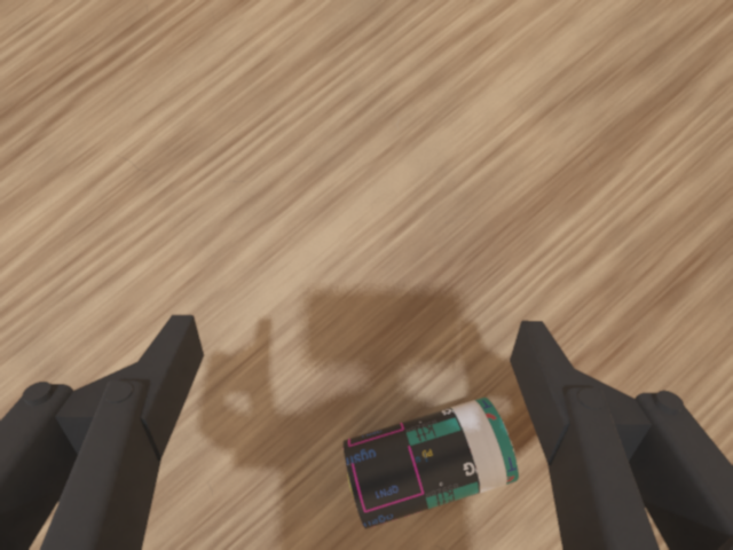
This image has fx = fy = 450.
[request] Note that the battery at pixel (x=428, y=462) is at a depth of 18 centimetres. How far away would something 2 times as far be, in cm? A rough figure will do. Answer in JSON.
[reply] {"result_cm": 36}
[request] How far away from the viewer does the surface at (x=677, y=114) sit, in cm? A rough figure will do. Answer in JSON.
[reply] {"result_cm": 24}
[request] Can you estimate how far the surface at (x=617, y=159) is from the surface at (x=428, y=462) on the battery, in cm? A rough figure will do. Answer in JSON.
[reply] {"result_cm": 18}
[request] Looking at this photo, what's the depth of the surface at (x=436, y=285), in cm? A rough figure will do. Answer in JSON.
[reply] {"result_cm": 23}
